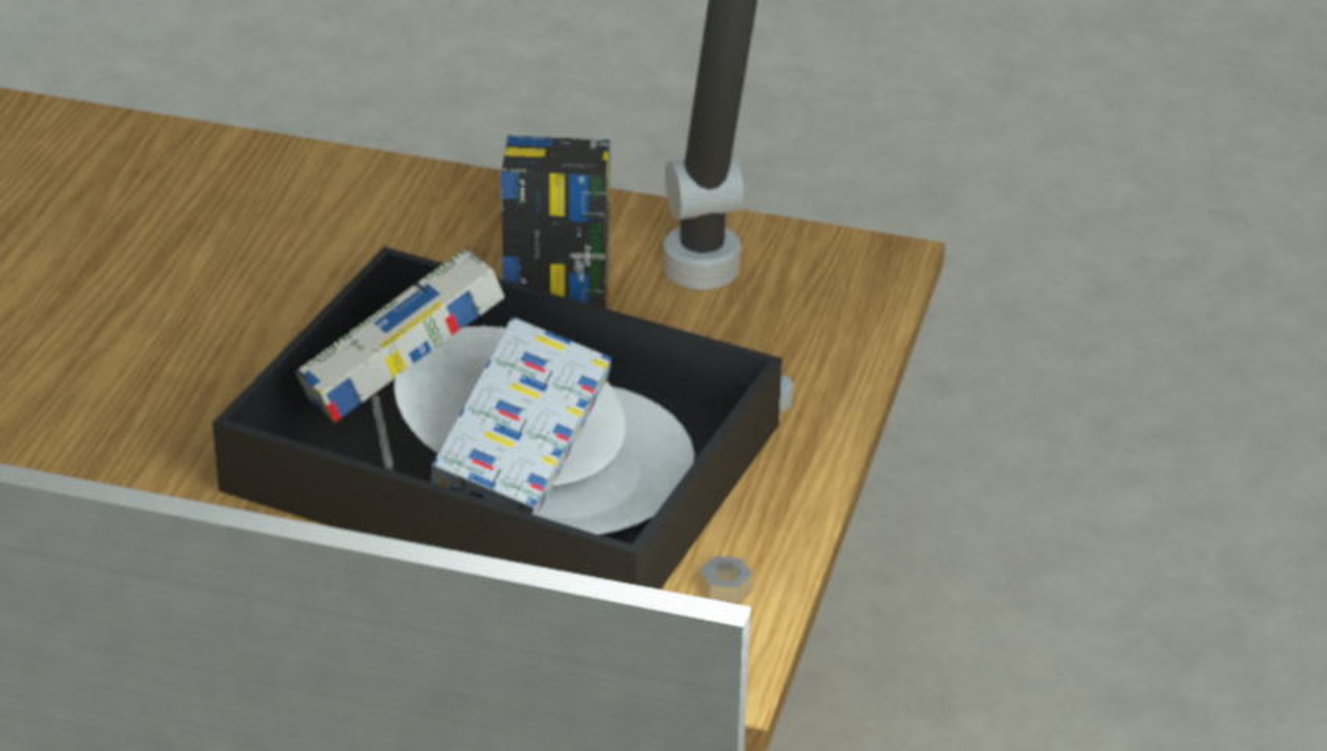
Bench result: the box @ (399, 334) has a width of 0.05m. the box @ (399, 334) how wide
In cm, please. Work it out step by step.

True size: about 5.0 cm (as stated)
There's nothing to calculate: the width is 5.0 cm.
